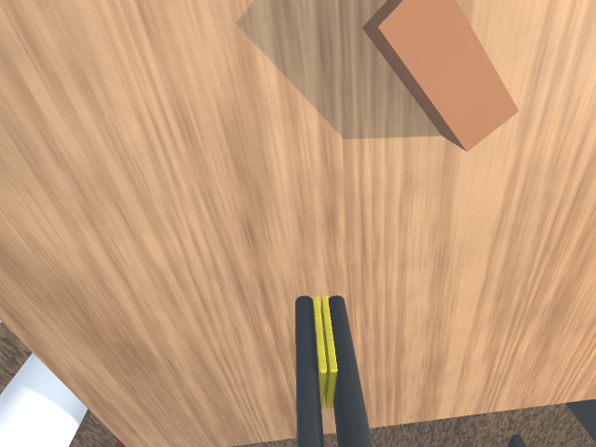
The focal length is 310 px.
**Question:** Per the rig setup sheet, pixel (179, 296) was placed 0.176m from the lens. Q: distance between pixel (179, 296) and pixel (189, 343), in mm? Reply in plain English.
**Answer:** I get 42 mm.

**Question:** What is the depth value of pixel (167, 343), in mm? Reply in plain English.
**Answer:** That's 197 mm.

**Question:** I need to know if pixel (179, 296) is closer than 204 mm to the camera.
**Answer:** yes

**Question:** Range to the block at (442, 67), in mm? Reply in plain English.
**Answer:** That's 100 mm.

